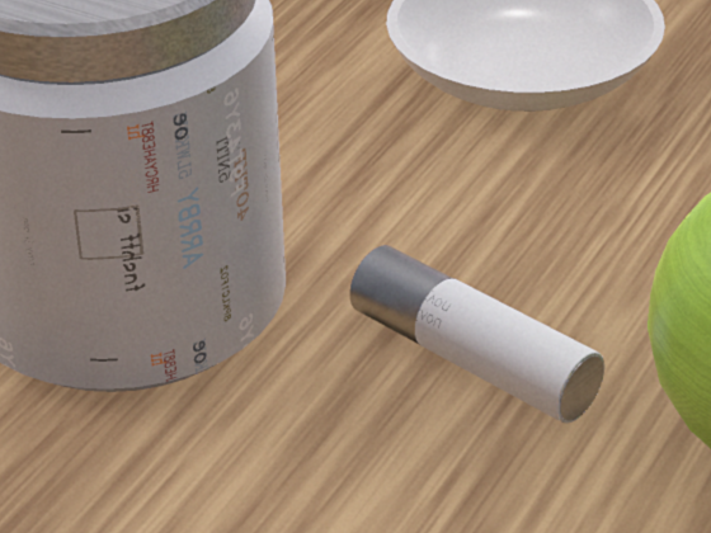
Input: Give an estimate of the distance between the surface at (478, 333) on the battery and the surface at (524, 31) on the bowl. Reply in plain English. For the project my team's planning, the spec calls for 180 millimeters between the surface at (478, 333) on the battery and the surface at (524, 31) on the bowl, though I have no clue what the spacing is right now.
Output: It's about 165 millimeters.
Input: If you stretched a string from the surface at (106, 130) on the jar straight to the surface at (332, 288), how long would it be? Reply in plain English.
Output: roughly 101 millimeters
